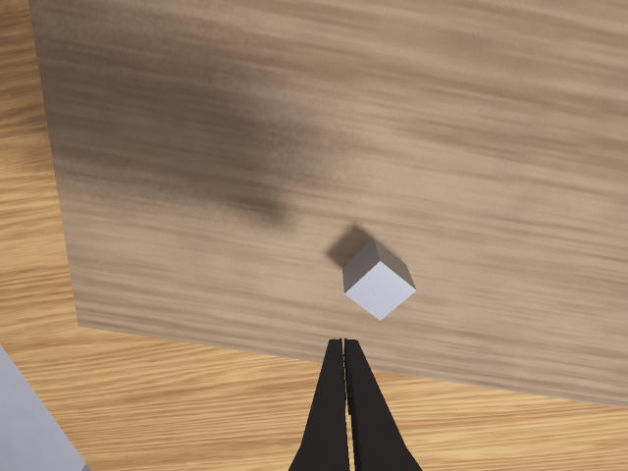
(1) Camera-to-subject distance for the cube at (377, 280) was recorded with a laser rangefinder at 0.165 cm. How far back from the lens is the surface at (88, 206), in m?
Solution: It's roughly 0.18 m from the lens.
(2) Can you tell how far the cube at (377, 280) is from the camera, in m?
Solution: I think there's been a mix-up: it looks like 0.165 m, not 0.165 cm.
